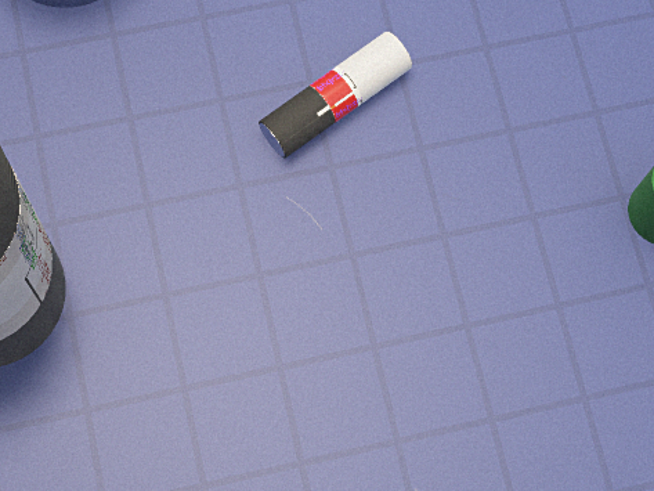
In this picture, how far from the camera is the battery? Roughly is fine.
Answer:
23 inches, roughly.
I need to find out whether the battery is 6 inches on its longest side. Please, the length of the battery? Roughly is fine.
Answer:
Around 3 inches, longest side.
